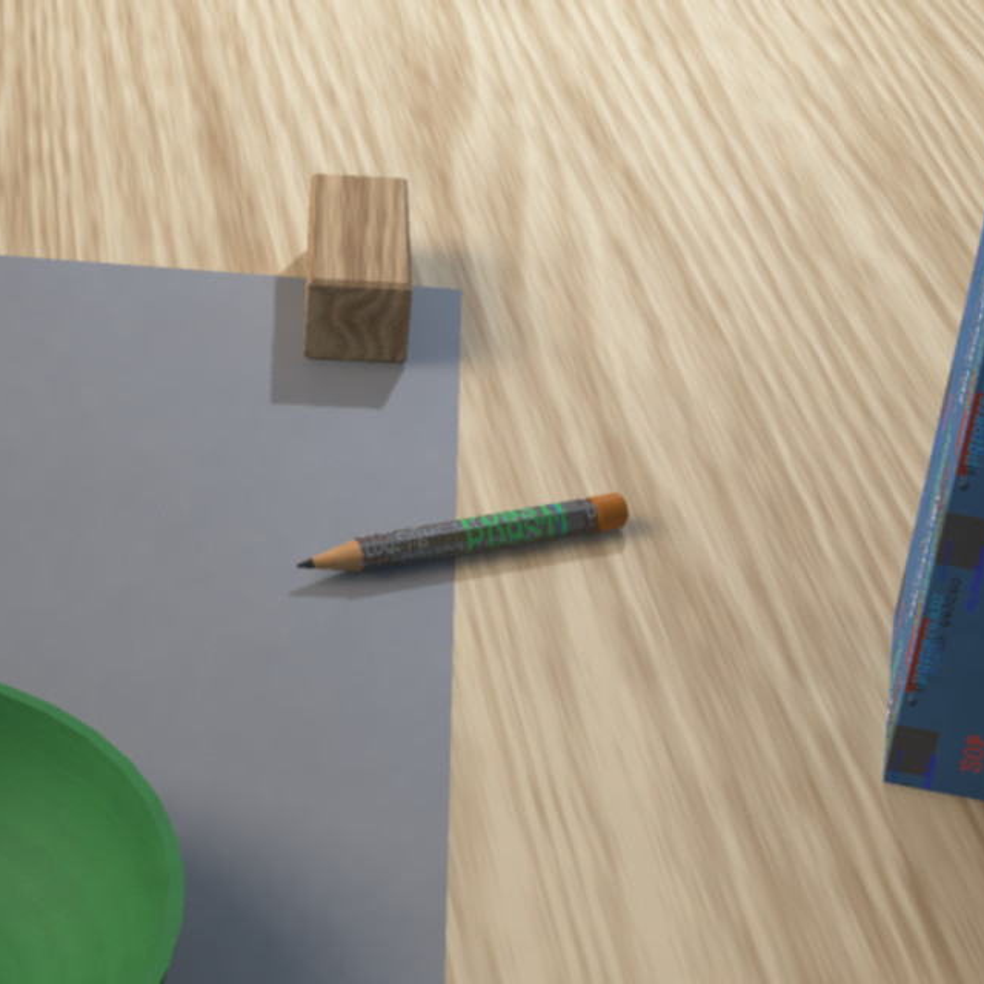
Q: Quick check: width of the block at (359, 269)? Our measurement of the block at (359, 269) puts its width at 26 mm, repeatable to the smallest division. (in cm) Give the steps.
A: Real size ≈ 2.6 cm (as stated)
So the width is 2.6 cm.
